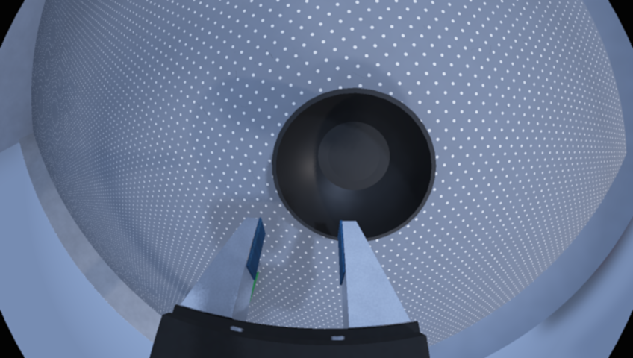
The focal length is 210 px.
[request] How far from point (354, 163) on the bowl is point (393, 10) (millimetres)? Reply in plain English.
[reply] Somewhere around 125 mm.
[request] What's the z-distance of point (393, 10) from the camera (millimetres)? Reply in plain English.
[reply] About 115 mm from the camera.
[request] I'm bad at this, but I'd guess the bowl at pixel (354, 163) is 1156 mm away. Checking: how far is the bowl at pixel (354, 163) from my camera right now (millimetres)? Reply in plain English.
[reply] Roughly 165 mm.
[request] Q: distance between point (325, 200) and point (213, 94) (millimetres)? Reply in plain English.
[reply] roughly 135 mm
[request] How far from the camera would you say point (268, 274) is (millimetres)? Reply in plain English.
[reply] 244 mm, roughly.
